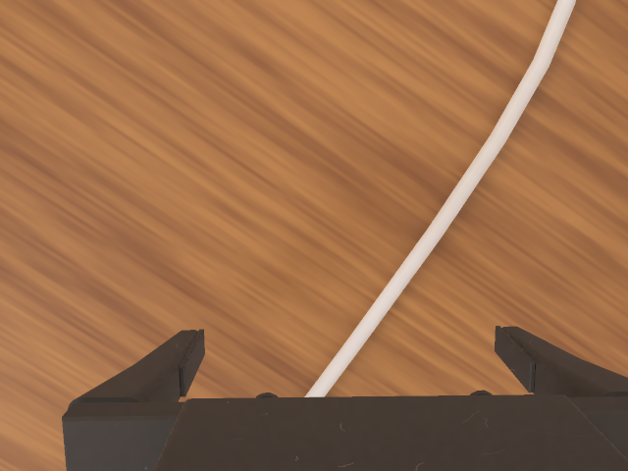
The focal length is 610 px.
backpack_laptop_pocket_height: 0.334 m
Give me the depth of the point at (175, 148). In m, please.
0.162
